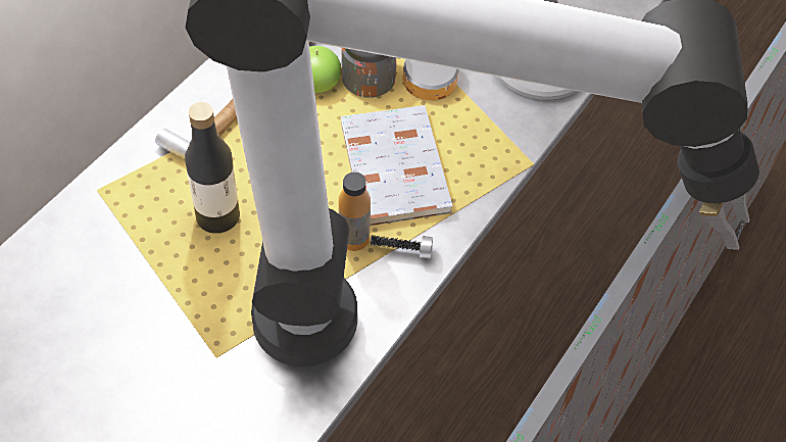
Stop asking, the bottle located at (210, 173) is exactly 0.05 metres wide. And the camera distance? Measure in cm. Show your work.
Actual size = 5.0 cm (as stated)
Endpoints: (187, 171), (232, 163)
Size in the image = √((232 - 187)² + (171 - 163)²) = 46 px
Focal length ≈ 1150 px
Distance from the camera = focal length × actual size / size in the image = 1150 × 5.0 / 46 = 125.0 cm
